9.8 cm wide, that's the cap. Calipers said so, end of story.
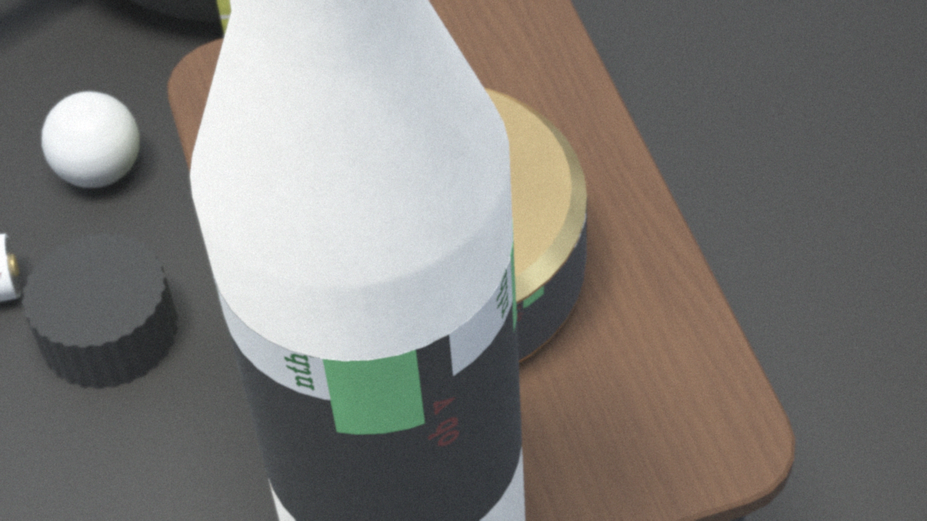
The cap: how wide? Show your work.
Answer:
True span ≈ 9.8 cm (given)
There's nothing to calculate: the width is 9.8 cm.
